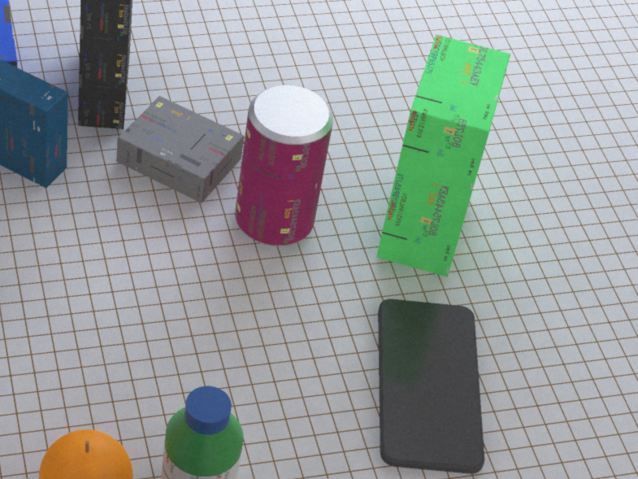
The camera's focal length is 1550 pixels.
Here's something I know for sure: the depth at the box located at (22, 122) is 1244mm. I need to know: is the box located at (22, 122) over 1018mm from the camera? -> Yep
